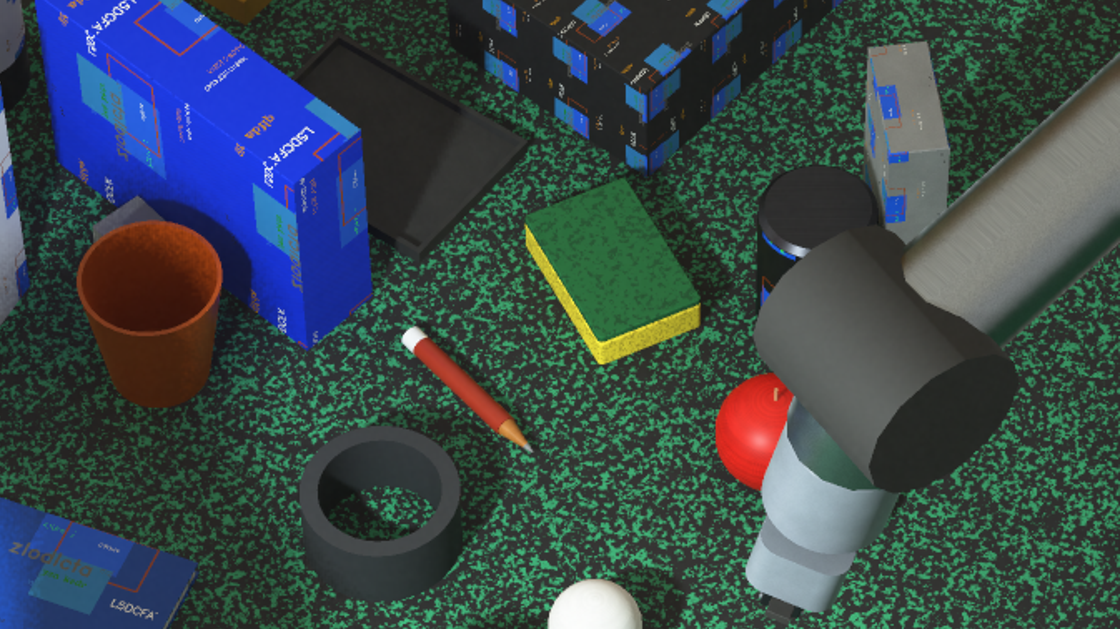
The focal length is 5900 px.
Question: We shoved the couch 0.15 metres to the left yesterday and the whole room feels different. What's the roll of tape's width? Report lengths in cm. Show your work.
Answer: Depth ≈ 357.7 cm
Edge pixels: (302, 517), (460, 510)
Span in the image = √((460 - 302)² + (517 - 510)²) = 158 px
Real span = depth · span in the image / focal length = 357.7 · 158 / 5900 = 9.6 cm
